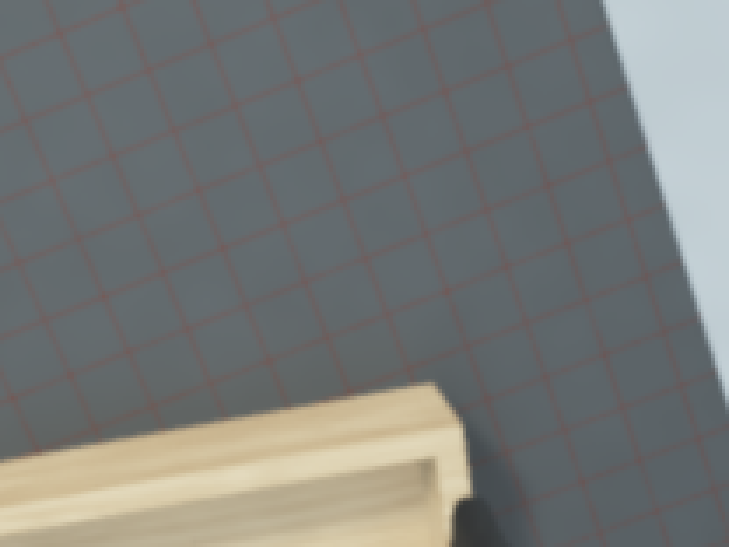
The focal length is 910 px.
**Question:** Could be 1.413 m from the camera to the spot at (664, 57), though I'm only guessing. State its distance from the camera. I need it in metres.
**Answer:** 1.226

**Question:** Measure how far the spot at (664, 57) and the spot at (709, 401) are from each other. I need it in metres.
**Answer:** 1.043

